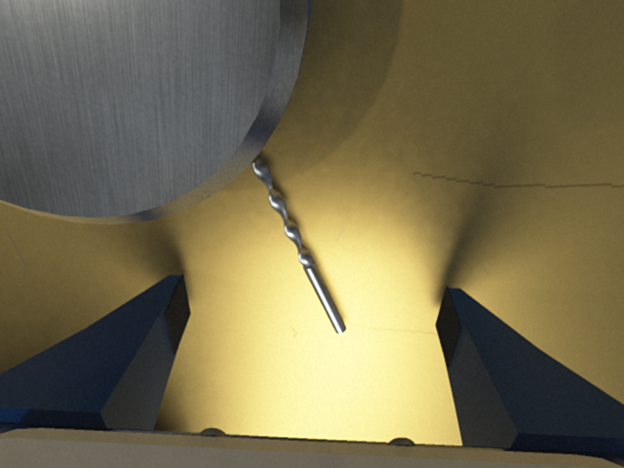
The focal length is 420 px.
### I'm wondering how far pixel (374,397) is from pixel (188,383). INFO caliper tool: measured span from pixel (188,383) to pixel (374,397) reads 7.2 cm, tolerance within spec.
7.2 cm

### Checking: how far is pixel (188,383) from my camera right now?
16.2 cm

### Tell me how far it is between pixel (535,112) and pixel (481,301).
6.2 cm

